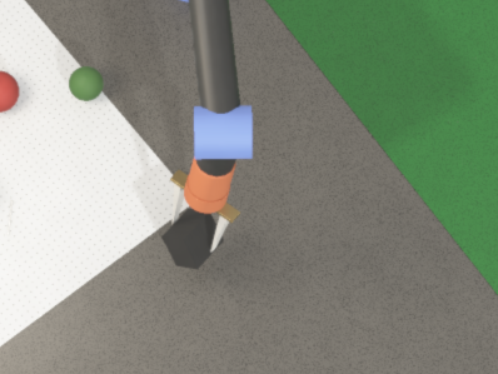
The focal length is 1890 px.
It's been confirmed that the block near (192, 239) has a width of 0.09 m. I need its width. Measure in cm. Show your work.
Real size ≈ 9.0 cm (as stated)
No estimate is needed, so the answer is 9.0 cm.
